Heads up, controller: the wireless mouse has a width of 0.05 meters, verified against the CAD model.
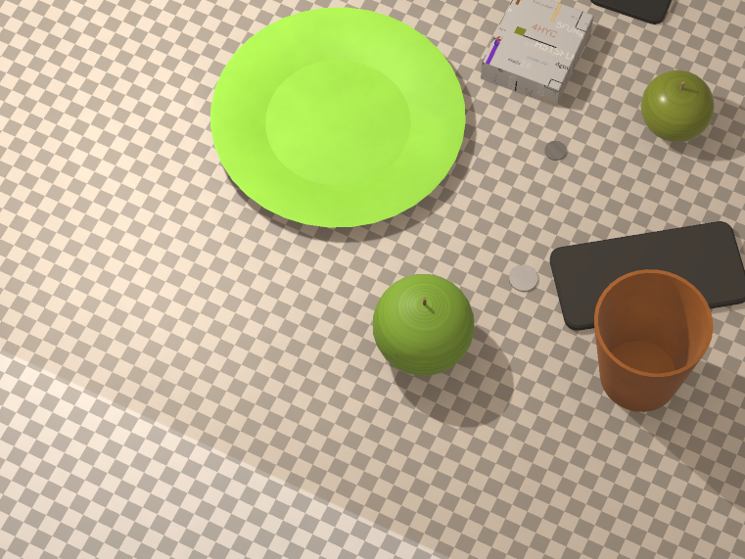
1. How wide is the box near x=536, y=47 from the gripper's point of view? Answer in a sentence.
Width-wise, the box near x=536, y=47 comes in at 0.07 meters.
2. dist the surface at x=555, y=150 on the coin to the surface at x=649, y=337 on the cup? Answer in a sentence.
In the real scene, the surface at x=555, y=150 on the coin and the surface at x=649, y=337 on the cup are separated by 0.19 meters, point to point.
